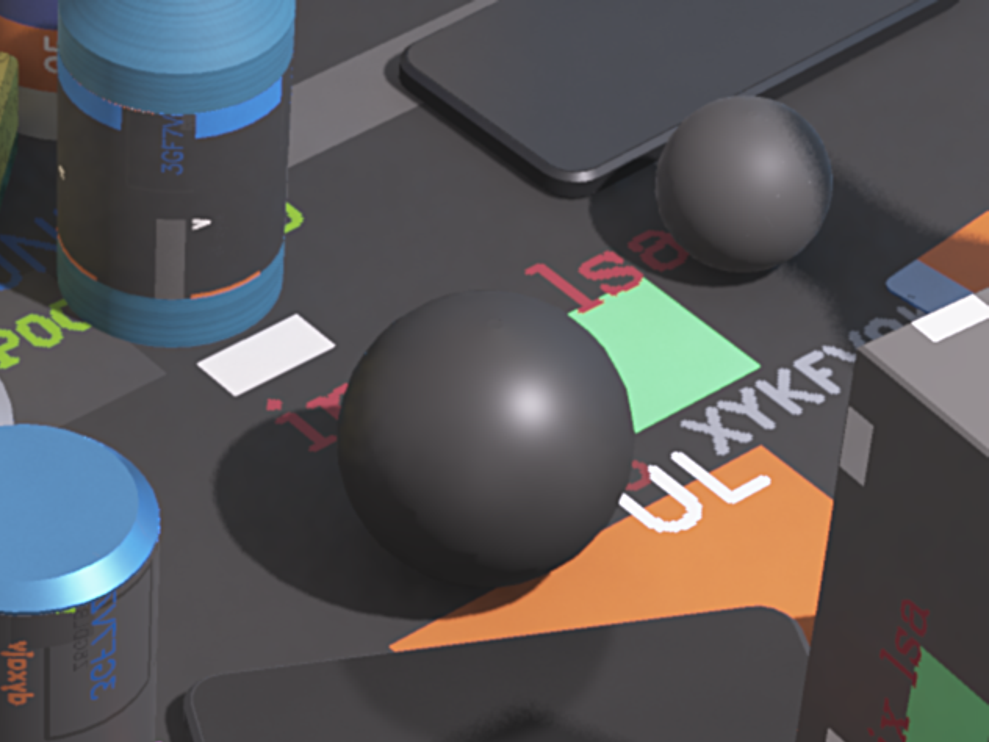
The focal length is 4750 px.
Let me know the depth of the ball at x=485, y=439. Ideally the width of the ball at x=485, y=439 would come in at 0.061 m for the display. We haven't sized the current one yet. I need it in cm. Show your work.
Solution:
True size ≈ 6.6 cm
Endpoints: (379, 544), (591, 332)
Apparent size = √((591 − 379)² + (544 − 332)²) = 300 px
Distance = focal length × true size / apparent size = 4750 × 6.6 / 300 = 104.5 cm
